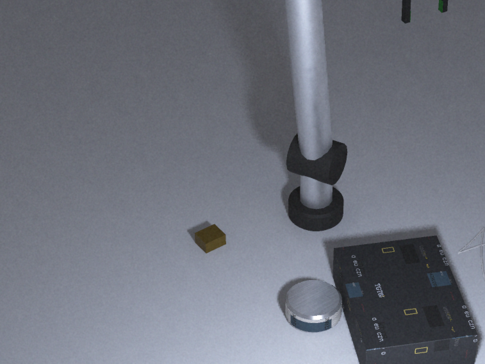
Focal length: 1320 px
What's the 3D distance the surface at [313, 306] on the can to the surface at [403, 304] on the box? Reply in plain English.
0.14 meters or so.
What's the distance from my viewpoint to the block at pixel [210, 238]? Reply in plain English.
It's about 2.11 meters away.
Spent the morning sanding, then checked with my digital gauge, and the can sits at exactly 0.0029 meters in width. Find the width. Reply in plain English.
It looks closer to 0.08 meters, so I'd double-check that 0.0029 meters.
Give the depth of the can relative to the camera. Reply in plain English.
1.97 meters from the camera.
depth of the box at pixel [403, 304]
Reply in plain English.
Depth: 1.94 meters.
